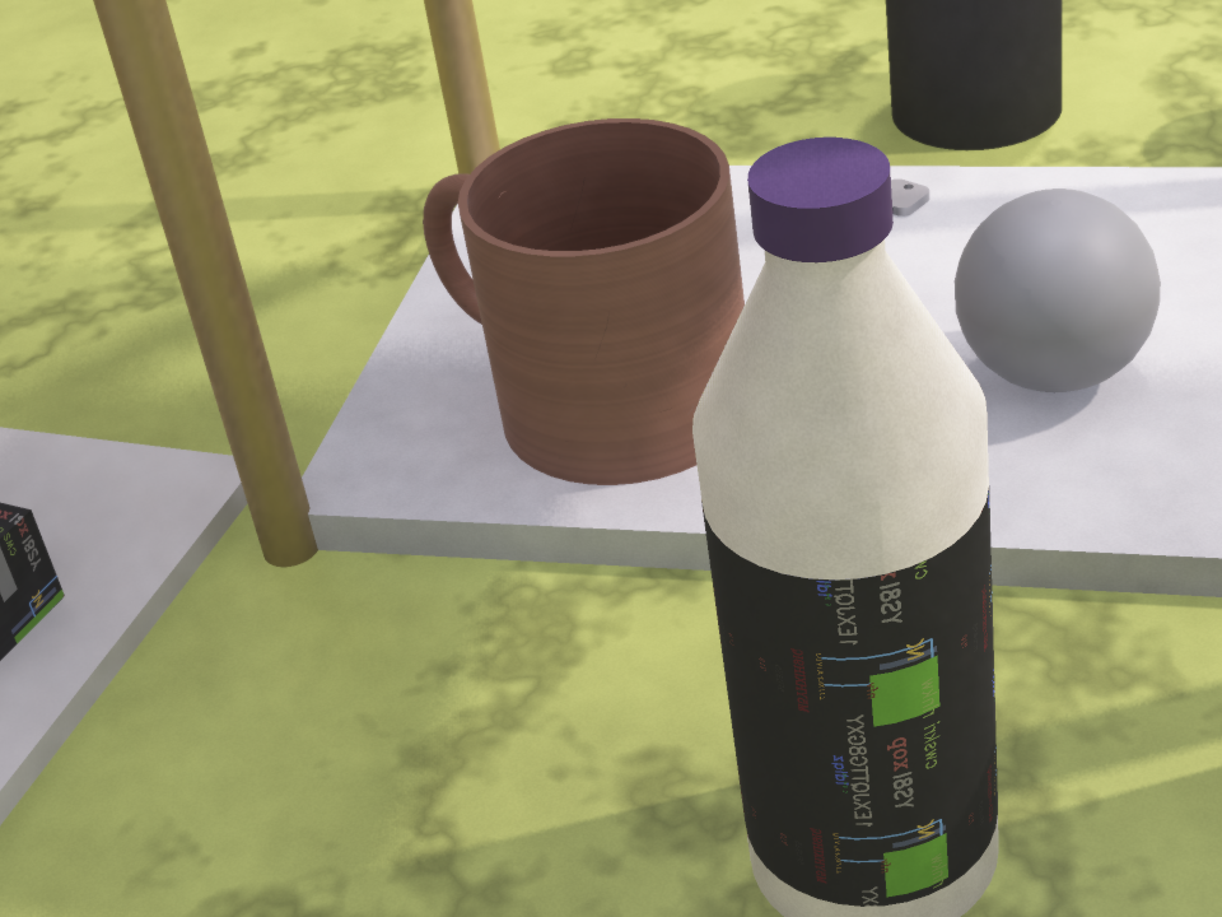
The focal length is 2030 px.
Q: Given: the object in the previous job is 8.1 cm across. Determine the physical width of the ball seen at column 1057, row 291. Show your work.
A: Depth ≈ 65.1 cm
Endpoints: (955, 290), (1160, 290)
Size in the image = 1160 − 955 = 205 px
Actual size = depth × size in the image / focal length = 65.1 × 205 / 2030 = 6.6 cm
